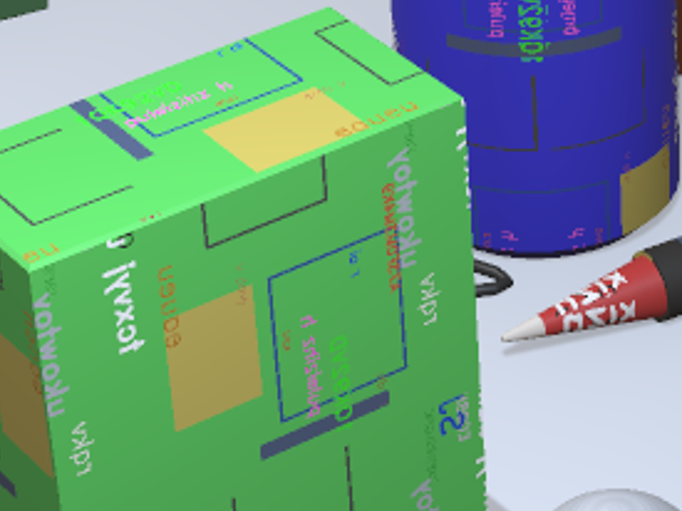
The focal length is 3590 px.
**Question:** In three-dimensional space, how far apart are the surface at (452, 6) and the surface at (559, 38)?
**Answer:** About 2.7 centimeters.

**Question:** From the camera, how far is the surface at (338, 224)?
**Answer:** About 60.3 centimeters.

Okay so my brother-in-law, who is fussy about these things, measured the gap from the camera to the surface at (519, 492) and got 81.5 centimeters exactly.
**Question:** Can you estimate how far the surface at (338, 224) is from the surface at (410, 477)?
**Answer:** About 5.9 centimeters.

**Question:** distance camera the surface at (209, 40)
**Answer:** About 99.9 centimeters.

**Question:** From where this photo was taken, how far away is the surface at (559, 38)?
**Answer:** About 85.4 centimeters.

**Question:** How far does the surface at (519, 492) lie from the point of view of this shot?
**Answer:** 81.5 centimeters.

